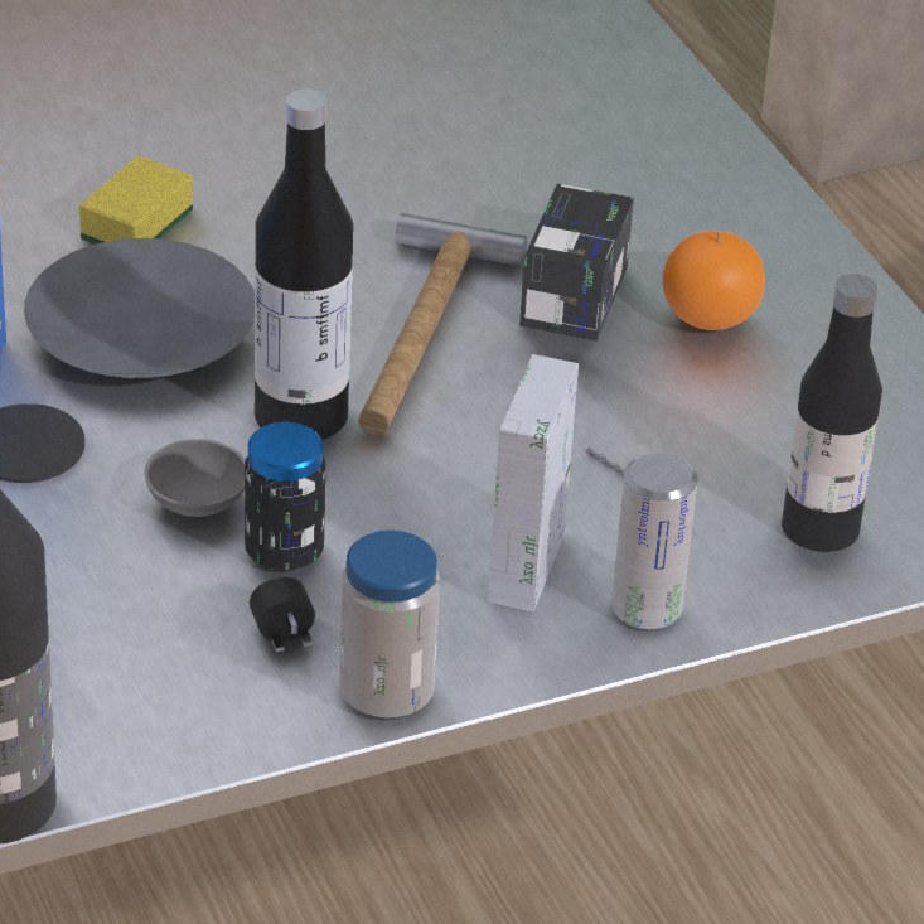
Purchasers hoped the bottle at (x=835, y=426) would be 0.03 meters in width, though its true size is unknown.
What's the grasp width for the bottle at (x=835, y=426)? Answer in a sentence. I'd estimate 0.06 meters.
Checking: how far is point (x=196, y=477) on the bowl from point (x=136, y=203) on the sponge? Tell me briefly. Around 0.33 meters.
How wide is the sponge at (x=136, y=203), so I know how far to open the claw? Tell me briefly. Approximately 0.07 meters.
